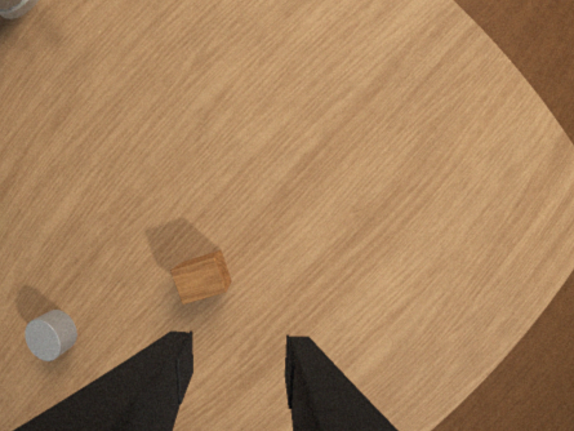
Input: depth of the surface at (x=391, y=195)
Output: Somewhere near 390 mm.
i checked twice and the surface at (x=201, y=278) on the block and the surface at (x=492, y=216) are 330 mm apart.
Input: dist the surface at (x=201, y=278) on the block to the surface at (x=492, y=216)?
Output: 330 mm
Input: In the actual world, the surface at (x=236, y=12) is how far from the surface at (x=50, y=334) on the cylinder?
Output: I get 417 mm.
